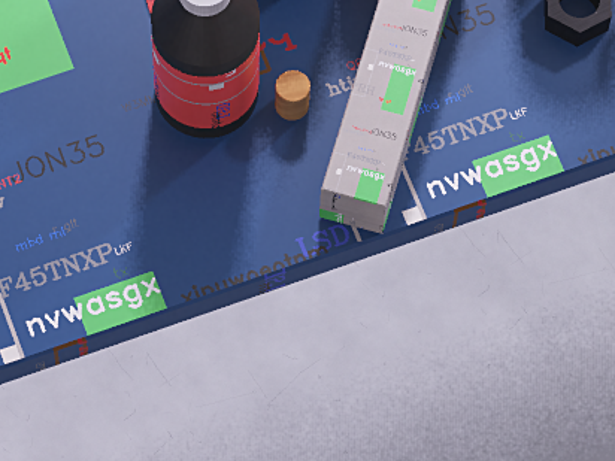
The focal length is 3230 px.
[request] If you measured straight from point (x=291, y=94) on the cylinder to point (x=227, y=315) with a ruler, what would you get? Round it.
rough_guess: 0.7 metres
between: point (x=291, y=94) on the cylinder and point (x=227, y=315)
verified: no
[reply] 0.9 metres
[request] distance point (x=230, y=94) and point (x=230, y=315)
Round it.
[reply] 0.9 metres
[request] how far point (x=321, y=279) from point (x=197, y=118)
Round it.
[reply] 0.9 metres
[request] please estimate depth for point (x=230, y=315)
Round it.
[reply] 2.8 metres
